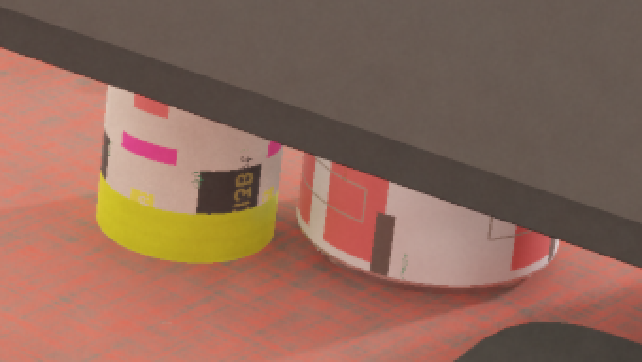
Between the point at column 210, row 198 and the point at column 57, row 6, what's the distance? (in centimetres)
9.9 cm
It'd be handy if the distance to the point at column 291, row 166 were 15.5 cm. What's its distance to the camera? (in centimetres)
105.4 cm
